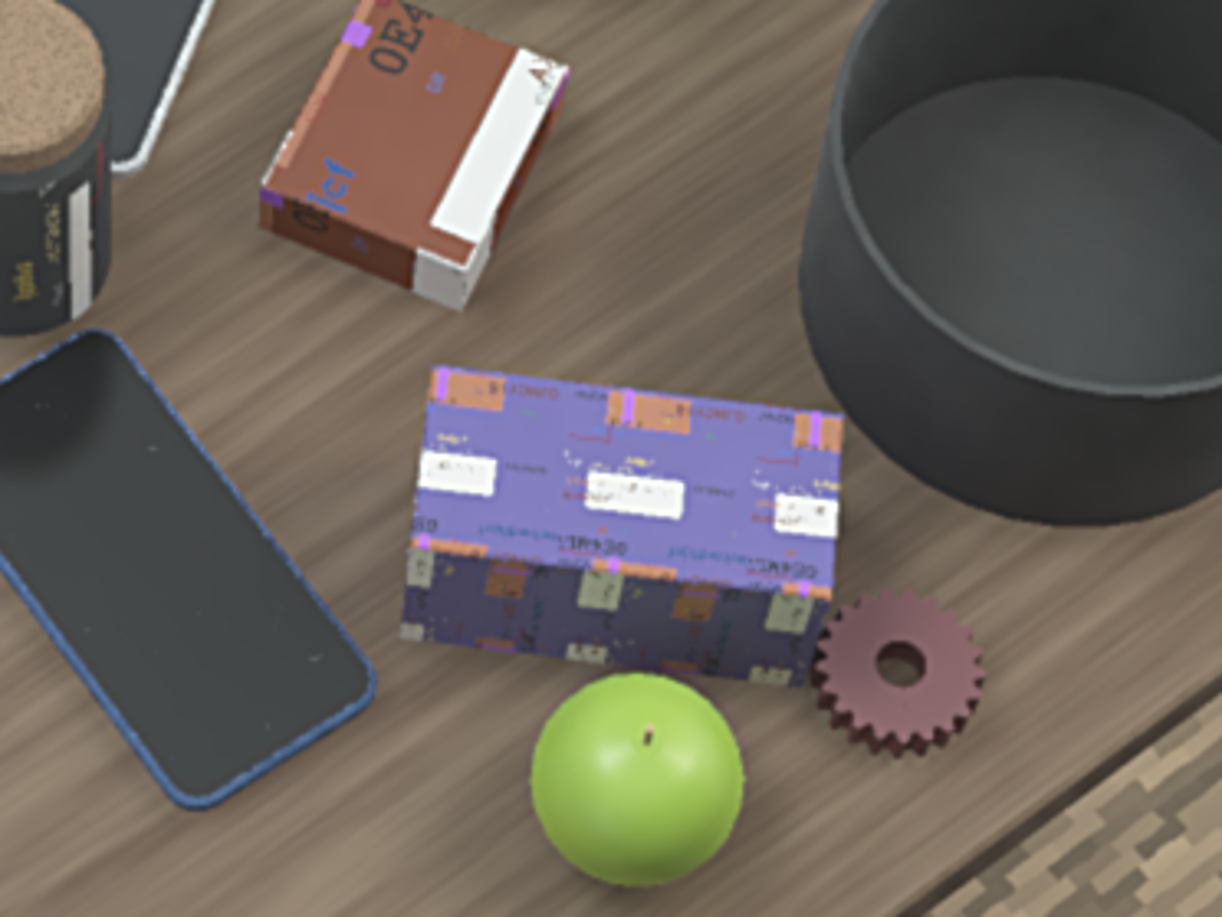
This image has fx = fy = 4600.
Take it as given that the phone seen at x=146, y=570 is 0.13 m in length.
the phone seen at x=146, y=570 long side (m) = 0.13
